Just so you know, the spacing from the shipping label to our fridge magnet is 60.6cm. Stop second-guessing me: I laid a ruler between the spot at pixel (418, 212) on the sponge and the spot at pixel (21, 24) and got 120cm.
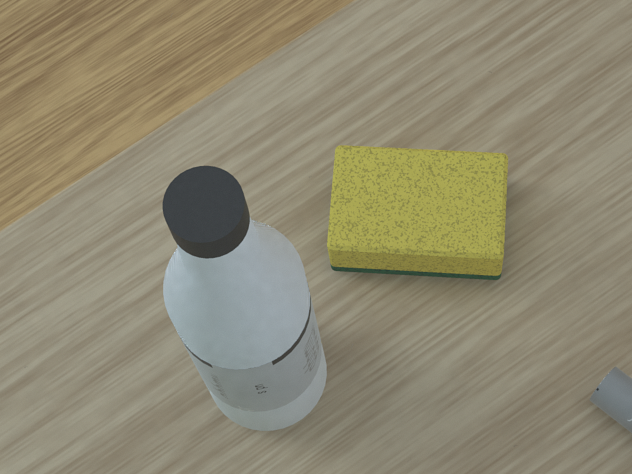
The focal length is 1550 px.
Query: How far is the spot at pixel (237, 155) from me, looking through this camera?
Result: Around 112.1cm
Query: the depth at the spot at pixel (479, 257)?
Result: Around 103.3cm
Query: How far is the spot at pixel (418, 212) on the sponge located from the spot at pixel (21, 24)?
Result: 120cm
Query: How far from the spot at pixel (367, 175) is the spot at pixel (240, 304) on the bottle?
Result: Around 24.4cm
